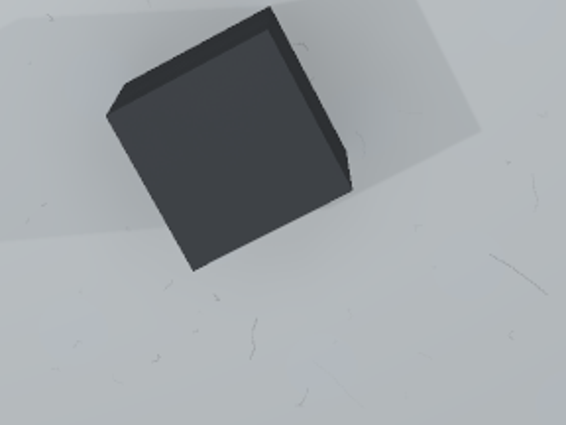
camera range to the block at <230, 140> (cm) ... 41.6
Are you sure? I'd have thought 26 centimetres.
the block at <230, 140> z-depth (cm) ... 41.6
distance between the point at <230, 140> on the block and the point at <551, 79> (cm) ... 10.8
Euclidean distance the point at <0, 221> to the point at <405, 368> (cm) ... 13.8
